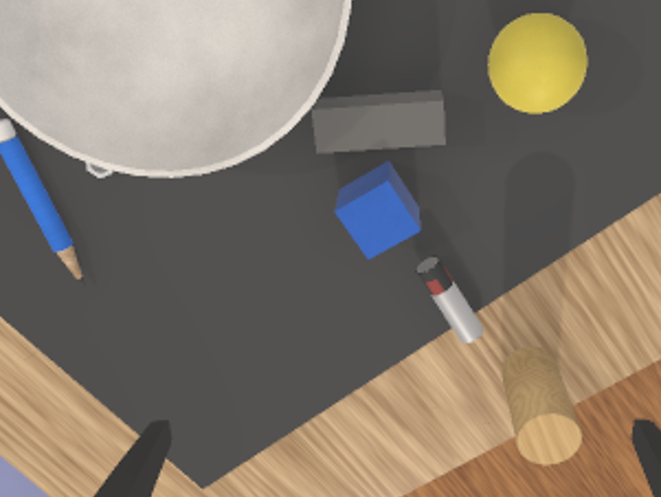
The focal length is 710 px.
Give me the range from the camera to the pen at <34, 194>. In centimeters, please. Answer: About 36.7 centimeters
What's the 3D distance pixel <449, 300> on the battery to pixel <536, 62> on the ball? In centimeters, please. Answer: About 13.4 centimeters
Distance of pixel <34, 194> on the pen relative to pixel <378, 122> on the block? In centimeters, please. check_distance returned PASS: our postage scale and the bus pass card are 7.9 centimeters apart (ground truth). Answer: About 17.8 centimeters
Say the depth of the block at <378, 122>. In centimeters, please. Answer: About 32.3 centimeters
